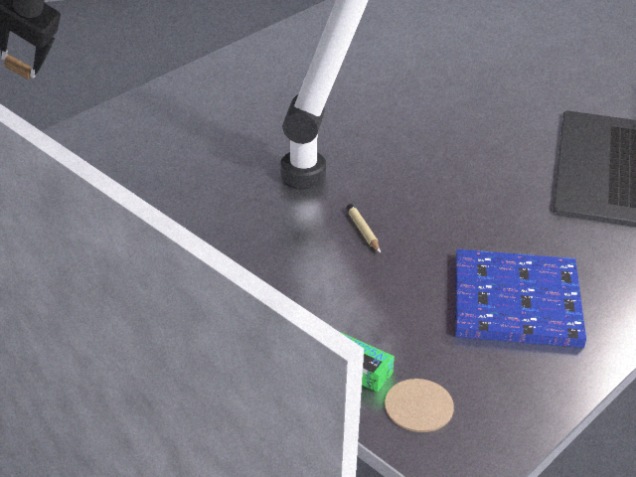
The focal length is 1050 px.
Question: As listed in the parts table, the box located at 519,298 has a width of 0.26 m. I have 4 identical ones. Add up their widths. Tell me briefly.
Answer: That would be 1.04 m.

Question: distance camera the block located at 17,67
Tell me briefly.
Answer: 2.51 m.

